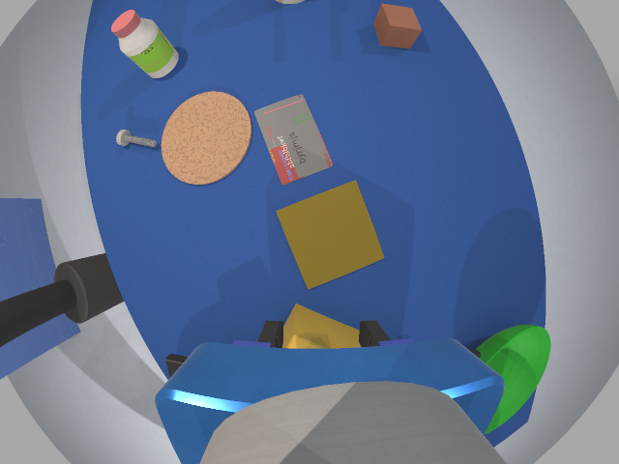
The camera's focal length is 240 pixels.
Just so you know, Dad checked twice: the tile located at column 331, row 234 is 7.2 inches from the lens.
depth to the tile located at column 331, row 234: 7.2 inches
